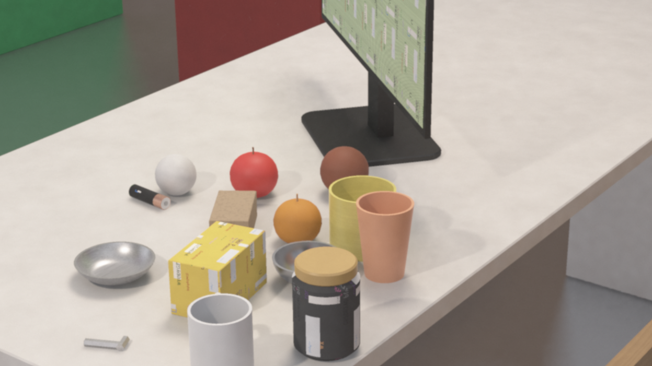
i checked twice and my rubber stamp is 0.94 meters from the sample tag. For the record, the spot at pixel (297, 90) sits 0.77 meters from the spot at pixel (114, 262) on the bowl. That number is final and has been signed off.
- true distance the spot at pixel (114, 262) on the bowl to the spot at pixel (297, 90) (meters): 0.77
